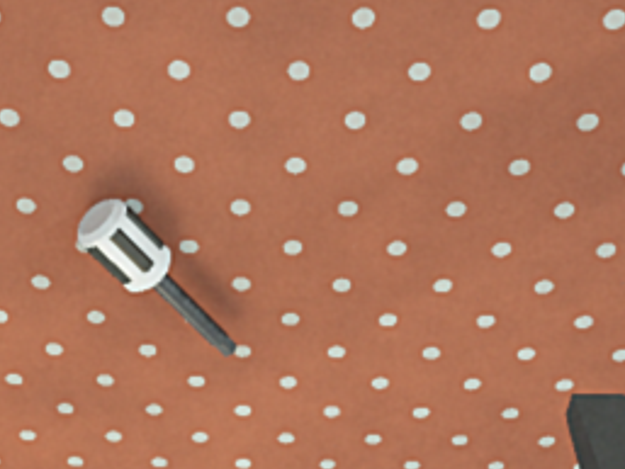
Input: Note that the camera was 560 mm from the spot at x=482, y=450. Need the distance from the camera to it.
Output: 560 mm.
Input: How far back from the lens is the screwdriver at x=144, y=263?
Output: About 416 mm.
